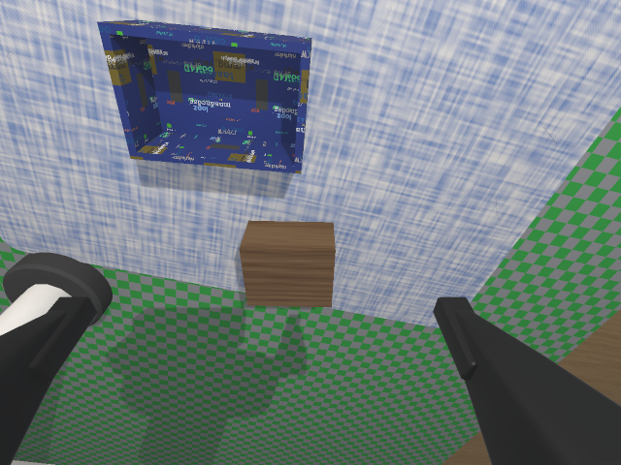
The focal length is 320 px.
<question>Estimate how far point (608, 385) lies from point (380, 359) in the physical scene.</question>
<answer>219 cm</answer>
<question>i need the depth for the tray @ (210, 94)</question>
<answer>22 cm</answer>
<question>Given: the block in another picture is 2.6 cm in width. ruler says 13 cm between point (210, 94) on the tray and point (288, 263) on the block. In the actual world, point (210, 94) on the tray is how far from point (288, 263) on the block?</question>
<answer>13 cm</answer>
